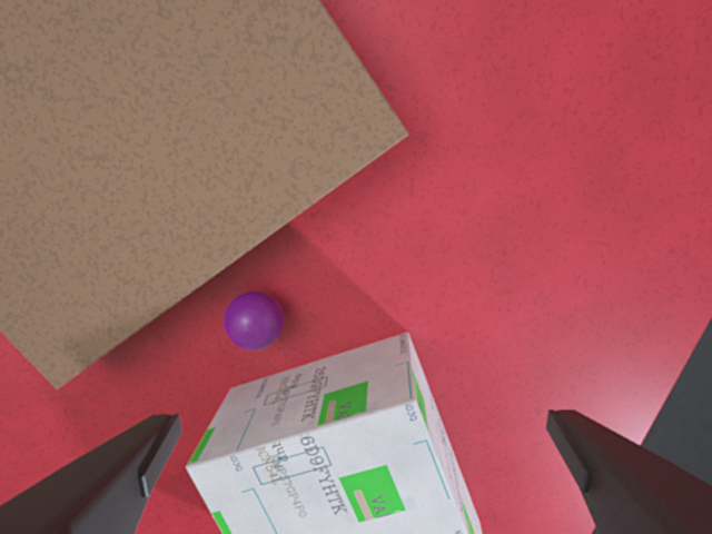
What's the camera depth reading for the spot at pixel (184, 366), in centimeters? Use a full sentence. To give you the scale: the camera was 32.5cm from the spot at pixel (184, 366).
The z-distance from the camera to the spot at pixel (184, 366) is 32.5cm.
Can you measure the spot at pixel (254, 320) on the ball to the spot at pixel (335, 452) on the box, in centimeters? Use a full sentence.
Measured in 3D, the distance from the spot at pixel (254, 320) on the ball to the spot at pixel (335, 452) on the box is 8.4cm.
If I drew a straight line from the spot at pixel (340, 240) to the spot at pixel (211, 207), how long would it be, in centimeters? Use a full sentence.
The direct distance between the spot at pixel (340, 240) and the spot at pixel (211, 207) works out to 8.1cm.
